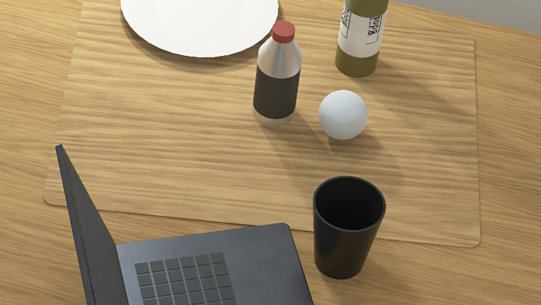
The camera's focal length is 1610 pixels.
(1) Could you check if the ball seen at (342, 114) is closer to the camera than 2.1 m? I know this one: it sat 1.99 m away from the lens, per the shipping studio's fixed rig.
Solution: yes
